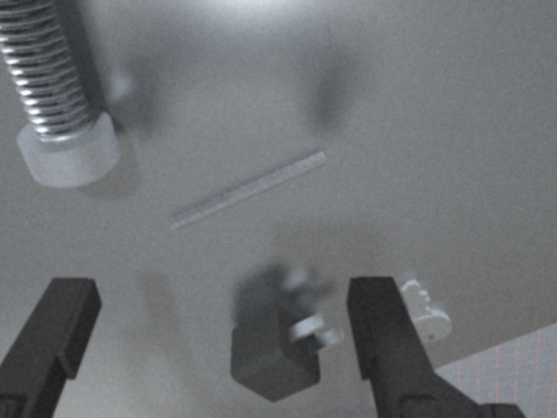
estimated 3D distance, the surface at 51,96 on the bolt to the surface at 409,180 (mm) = 110
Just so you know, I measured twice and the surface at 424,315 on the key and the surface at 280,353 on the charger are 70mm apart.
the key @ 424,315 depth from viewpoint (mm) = 206
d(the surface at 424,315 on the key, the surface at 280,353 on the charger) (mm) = 70
